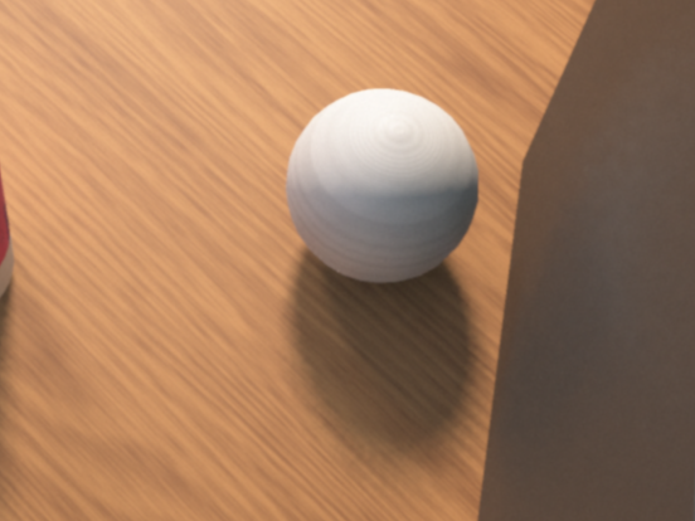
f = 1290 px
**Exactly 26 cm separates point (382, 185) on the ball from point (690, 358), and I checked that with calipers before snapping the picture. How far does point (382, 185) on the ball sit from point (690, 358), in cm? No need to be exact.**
26

